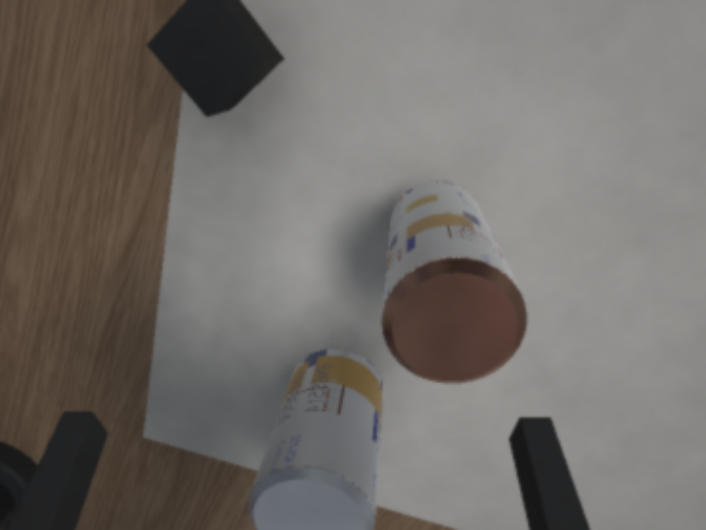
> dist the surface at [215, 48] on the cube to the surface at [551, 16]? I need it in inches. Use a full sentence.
In the real scene, the surface at [215, 48] on the cube and the surface at [551, 16] are separated by 6.5 inches, point to point.
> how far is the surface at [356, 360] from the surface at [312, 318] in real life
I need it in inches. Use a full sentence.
The distance from the surface at [312, 318] to the surface at [356, 360] is 1.6 inches.
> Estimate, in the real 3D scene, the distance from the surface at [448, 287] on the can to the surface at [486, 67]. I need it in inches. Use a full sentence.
A straight line from the surface at [448, 287] on the can to the surface at [486, 67] would be 6 inches long.
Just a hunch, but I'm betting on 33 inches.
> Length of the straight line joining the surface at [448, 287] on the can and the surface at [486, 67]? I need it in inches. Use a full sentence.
As the crow flies, the surface at [448, 287] on the can to the surface at [486, 67] is 6 inches.
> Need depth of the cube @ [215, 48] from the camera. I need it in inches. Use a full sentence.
The z-distance from the camera to the cube @ [215, 48] is 9.8 inches.
